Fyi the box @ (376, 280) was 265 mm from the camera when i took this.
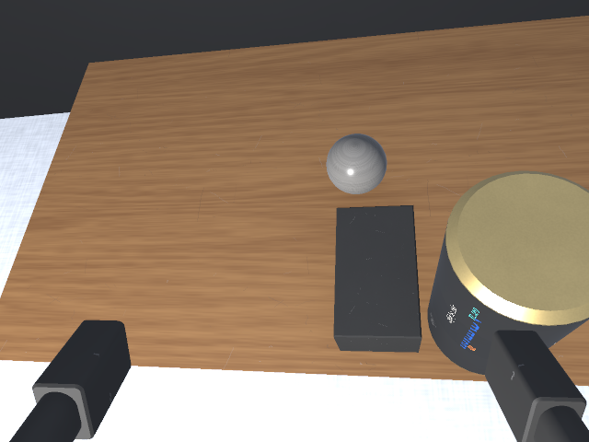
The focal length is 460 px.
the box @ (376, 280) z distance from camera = 265 mm.
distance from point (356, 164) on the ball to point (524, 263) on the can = 151 mm.
